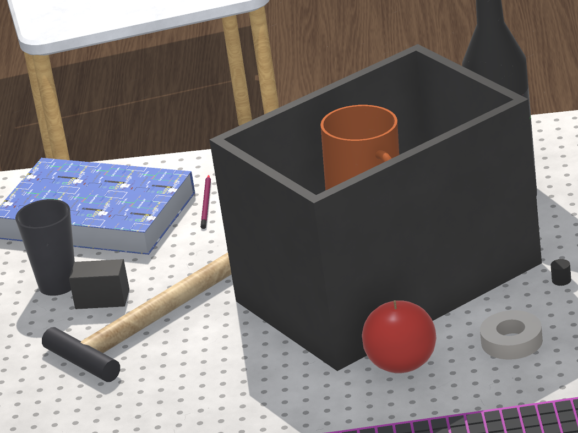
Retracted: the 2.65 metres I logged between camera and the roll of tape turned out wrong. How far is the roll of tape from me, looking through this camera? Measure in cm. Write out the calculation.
Real size ≈ 6.8 cm
Opposite edges: (480, 334), (541, 334)
Size in the image = 541 - 480 = 61 px
Focal length ≈ 2370 px
Distance from the camera = focal length · real size / size in the image = 2370 · 6.8 / 61 = 264.2 cm
